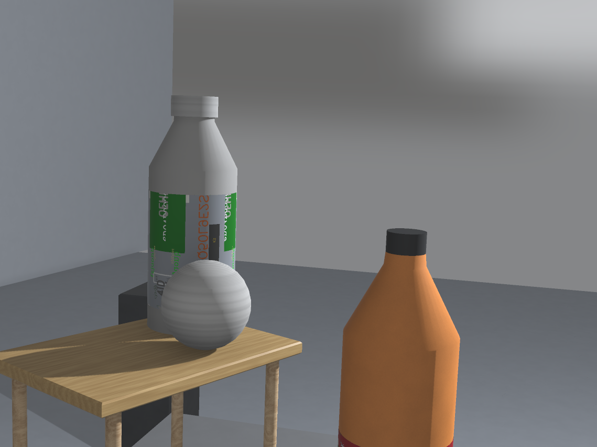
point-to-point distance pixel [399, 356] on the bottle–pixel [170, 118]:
5.492 metres.
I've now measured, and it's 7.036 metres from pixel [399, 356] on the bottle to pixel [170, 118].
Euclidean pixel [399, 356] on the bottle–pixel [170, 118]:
7.036 metres.
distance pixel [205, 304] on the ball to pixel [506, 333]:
4.663 metres.
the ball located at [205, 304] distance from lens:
0.577 metres.
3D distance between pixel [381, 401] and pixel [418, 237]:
0.156 metres.
